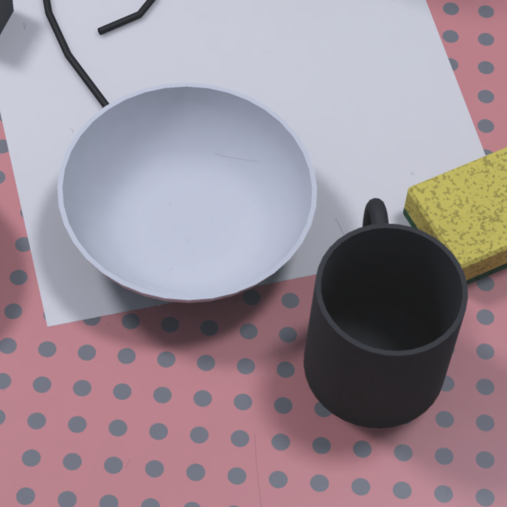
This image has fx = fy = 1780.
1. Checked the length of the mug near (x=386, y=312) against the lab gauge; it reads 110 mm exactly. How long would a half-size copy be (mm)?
It works out to 55 mm.
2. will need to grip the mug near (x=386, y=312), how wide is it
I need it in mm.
74 mm wide.
